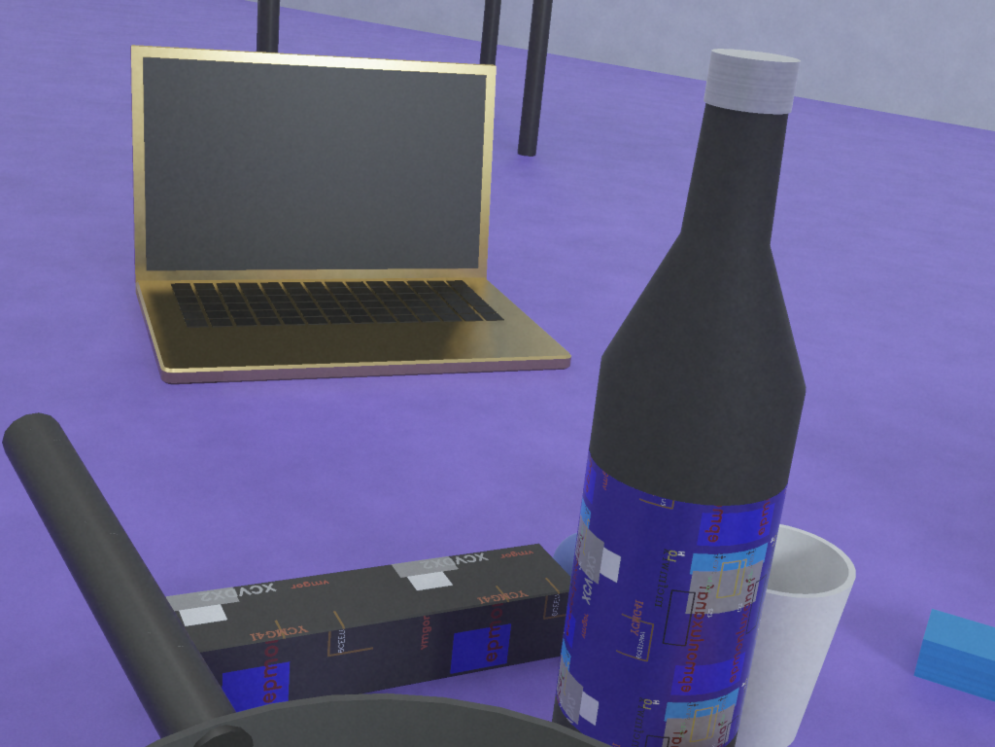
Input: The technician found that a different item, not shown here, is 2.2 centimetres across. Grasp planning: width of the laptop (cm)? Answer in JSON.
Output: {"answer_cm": 31.9}
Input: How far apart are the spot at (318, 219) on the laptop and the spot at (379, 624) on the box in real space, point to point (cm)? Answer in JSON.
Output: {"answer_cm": 60.7}
